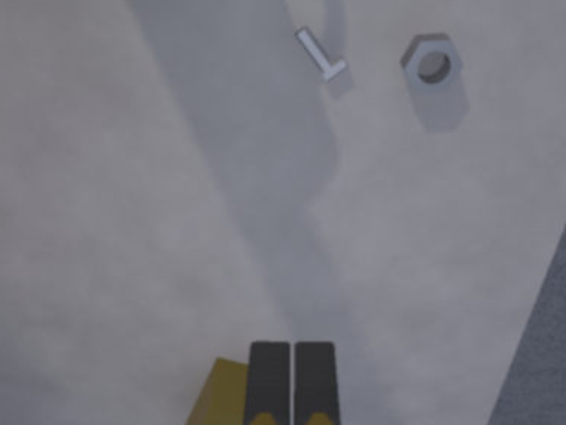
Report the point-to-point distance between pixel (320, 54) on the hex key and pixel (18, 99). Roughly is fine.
The distance is about 0.2 m.
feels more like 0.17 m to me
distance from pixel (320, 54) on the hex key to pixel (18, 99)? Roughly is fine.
Straight line: 0.2 m.
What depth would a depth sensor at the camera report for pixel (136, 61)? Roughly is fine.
The depth is 0.34 m.
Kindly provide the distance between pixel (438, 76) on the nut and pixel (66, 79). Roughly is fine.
Straight line: 0.24 m.
